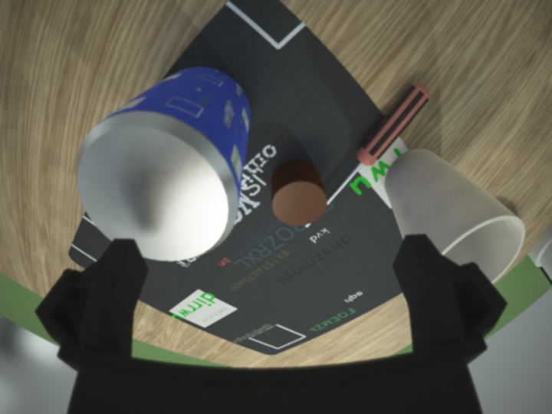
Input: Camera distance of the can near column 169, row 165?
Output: 3.6 in
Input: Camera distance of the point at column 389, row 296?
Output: 13.4 in
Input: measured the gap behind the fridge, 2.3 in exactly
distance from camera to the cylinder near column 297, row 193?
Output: 7.7 in
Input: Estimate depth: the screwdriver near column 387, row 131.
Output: 7.3 in
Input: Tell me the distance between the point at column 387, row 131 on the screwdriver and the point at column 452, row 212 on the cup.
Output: 3.1 in
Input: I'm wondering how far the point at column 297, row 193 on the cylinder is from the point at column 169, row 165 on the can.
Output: 4.6 in
